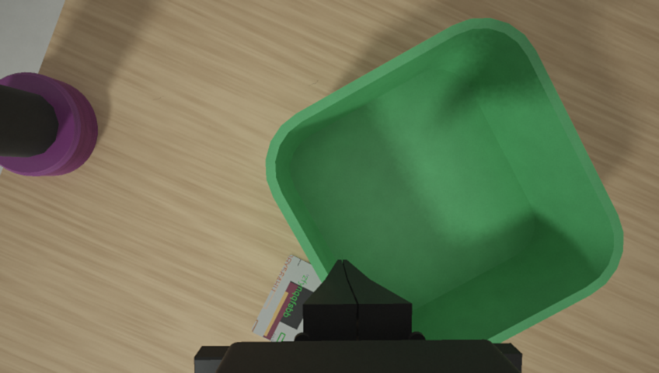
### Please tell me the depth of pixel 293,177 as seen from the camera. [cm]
about 24.7 cm

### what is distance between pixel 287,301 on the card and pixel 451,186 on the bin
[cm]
about 19.3 cm

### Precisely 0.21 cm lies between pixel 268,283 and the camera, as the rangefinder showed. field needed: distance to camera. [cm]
It looks closer to 25.5 cm, so I'd double-check that 0.21 cm.

